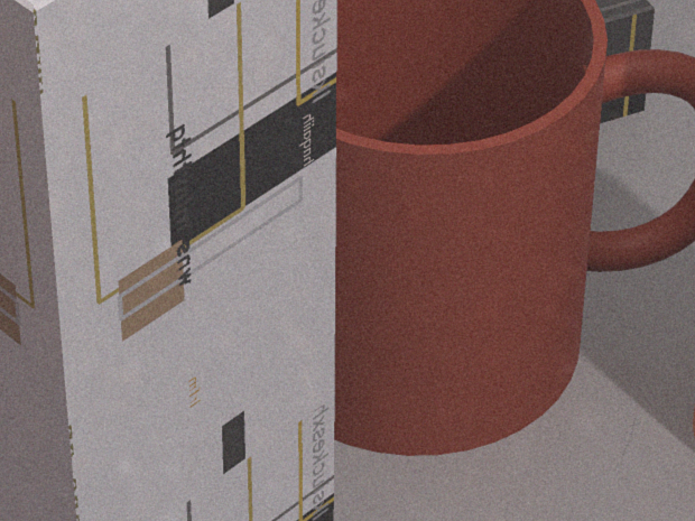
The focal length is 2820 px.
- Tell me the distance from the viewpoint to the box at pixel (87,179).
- Close to 502 millimeters.
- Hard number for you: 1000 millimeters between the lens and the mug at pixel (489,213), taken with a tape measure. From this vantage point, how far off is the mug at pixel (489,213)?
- It's 1000 millimeters.
